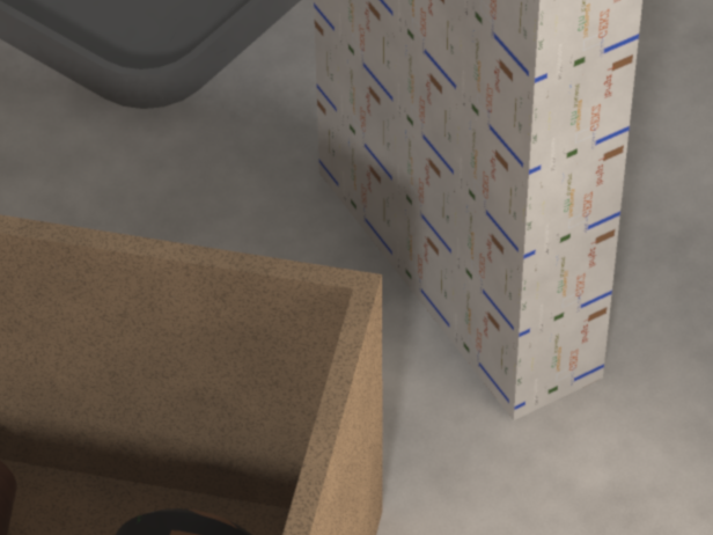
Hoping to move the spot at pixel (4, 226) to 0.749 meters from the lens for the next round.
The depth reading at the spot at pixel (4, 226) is 1.073 meters.
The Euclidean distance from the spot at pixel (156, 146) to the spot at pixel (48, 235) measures 0.275 meters.
